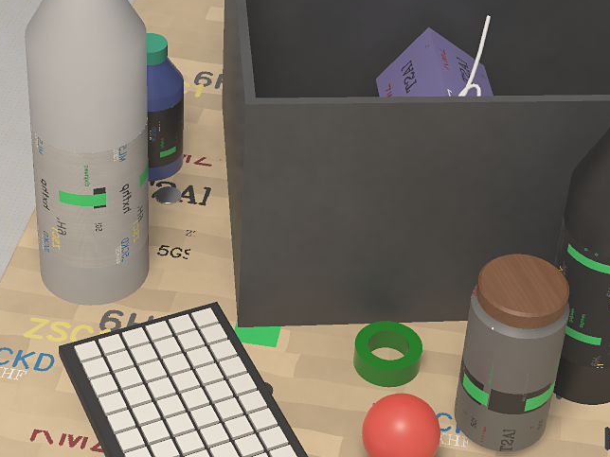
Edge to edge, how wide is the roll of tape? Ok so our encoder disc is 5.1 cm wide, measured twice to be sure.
5.1 cm
